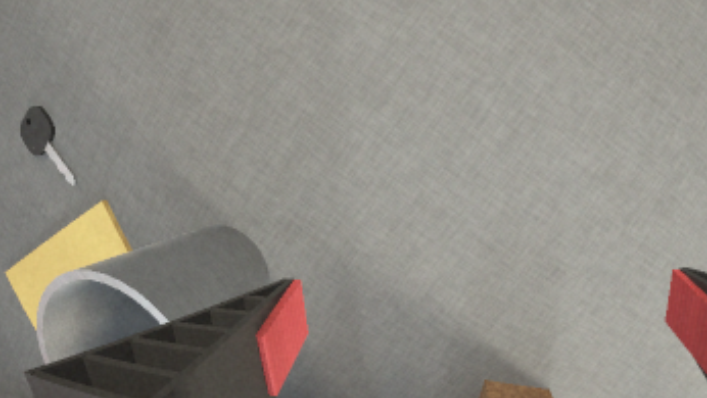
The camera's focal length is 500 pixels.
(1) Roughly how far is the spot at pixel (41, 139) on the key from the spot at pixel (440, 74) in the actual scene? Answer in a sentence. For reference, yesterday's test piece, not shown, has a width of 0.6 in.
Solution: The spot at pixel (41, 139) on the key and the spot at pixel (440, 74) are 8.6 in apart.
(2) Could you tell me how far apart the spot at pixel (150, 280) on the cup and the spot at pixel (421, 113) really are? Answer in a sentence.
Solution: The direct distance between the spot at pixel (150, 280) on the cup and the spot at pixel (421, 113) works out to 5.1 in.
